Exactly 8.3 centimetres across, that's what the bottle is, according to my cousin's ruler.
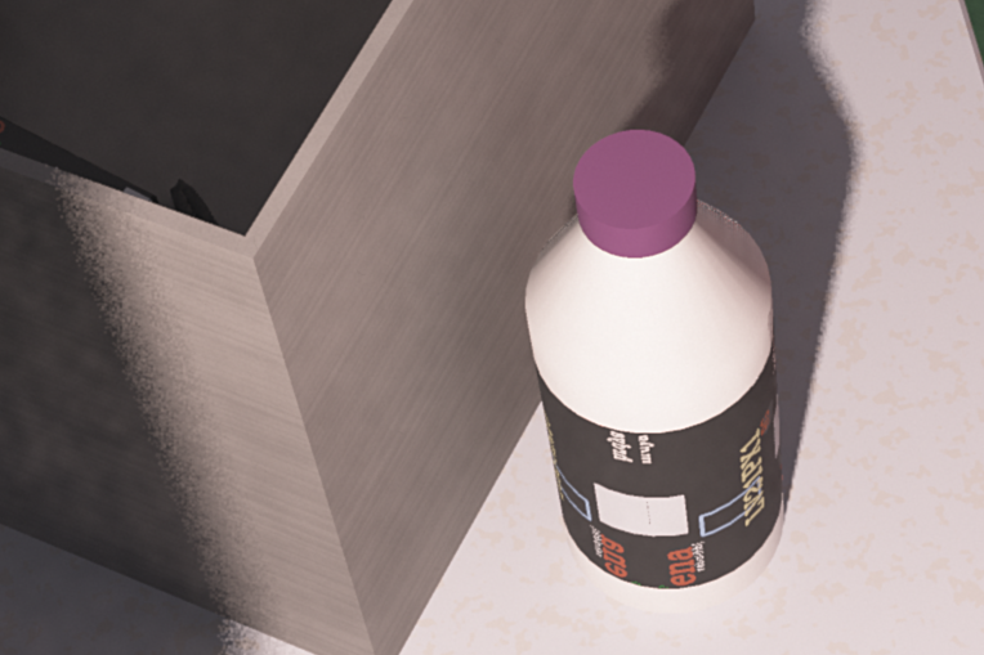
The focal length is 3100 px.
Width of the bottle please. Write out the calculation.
Actual size ≈ 8.3 cm (given)
There's nothing to calculate: the width is 8.3 cm.
